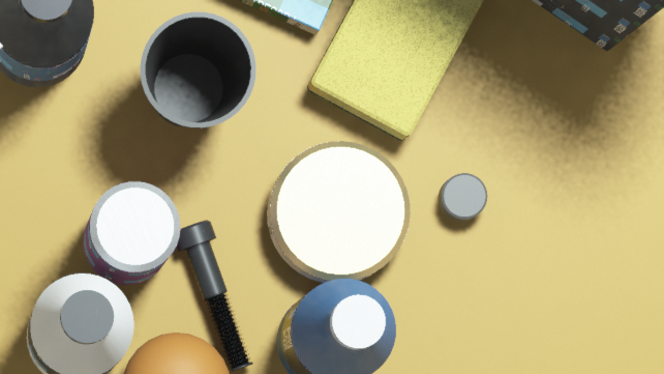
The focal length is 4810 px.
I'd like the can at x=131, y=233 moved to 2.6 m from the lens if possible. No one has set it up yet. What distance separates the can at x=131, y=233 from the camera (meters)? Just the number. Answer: 2.8
